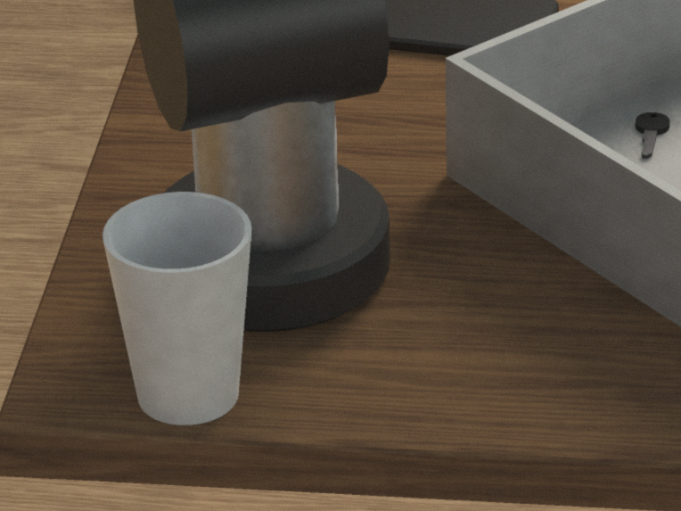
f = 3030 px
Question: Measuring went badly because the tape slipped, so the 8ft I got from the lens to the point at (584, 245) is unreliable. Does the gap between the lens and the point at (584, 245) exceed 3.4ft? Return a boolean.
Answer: True

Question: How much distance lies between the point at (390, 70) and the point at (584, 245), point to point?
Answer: 0.8ft.

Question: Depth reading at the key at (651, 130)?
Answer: 5.6ft.

